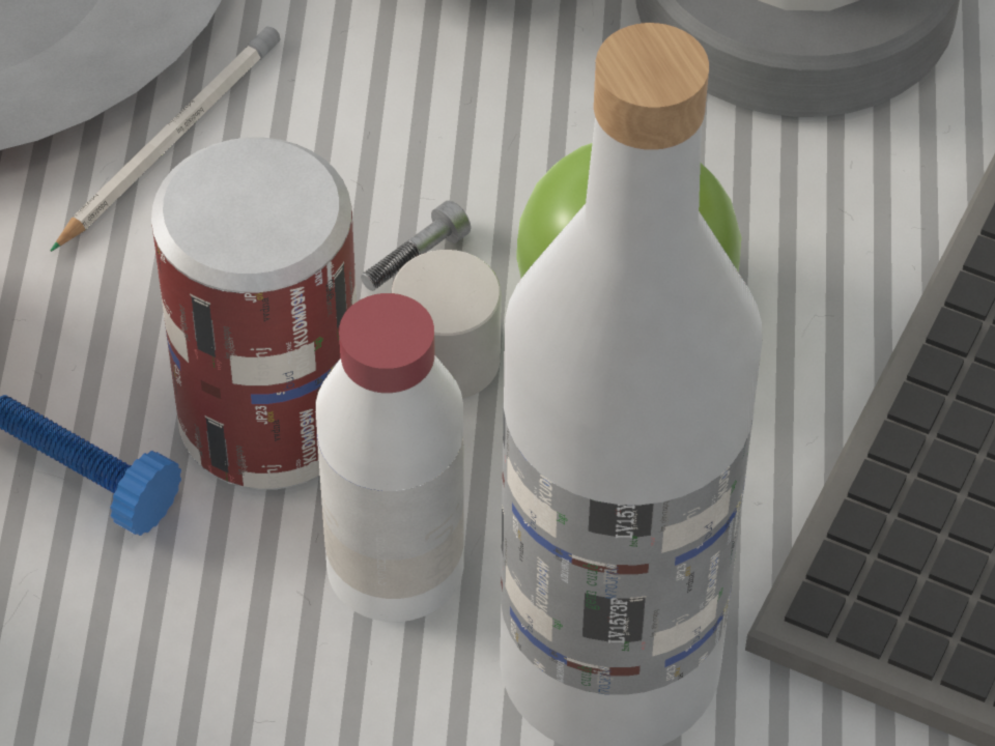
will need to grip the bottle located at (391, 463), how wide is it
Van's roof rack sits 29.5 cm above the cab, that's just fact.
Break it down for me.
Depth ≈ 99.1 cm
Opposite edges: (320, 458), (463, 456)
Apparent span = √((463 − 320)² + (458 − 456)²) = 143 px
Focal length ≈ 3040 px
Physical span = depth × apparent span ÷ focal length = 99.1 × 143 ÷ 3040 = 4.7 cm
